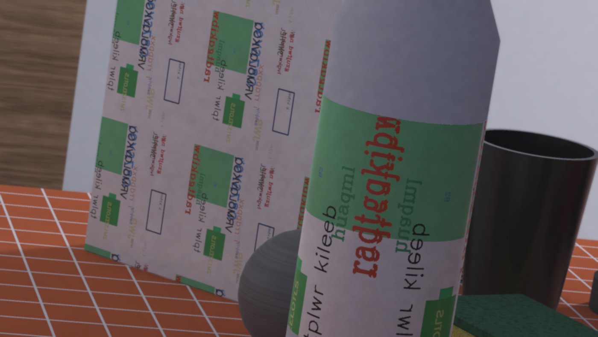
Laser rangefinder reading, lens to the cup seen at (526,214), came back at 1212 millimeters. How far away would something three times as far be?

Going by the figure you gave, it's 3636 millimeters.

